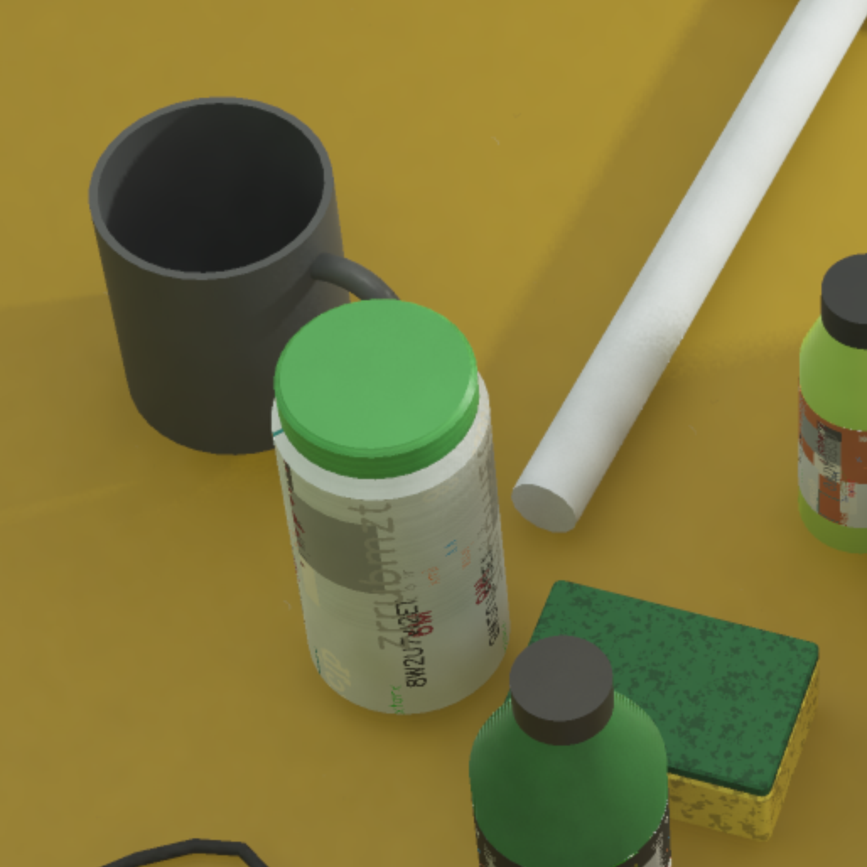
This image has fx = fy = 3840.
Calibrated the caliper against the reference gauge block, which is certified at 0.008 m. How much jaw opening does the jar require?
About 0.066 m.
